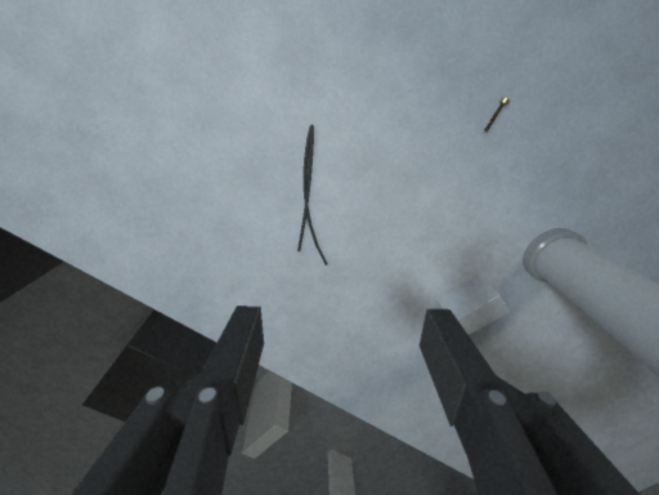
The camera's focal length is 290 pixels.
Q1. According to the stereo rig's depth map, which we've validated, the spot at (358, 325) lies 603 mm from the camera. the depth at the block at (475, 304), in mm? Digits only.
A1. 521

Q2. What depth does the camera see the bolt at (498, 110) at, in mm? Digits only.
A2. 427

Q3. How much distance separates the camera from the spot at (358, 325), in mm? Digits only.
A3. 603

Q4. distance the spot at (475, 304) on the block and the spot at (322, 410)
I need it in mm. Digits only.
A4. 2173

